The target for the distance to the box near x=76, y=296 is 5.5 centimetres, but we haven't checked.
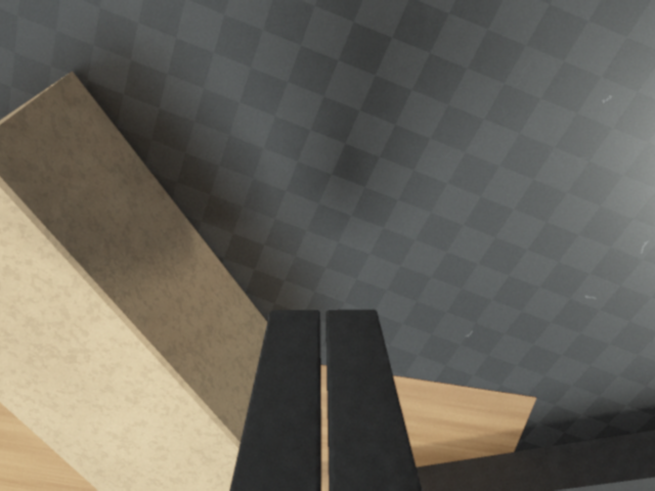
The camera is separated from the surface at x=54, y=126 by 11.8 centimetres.
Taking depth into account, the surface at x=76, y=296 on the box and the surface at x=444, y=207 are 7.9 centimetres apart.
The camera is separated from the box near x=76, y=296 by 11.3 centimetres.
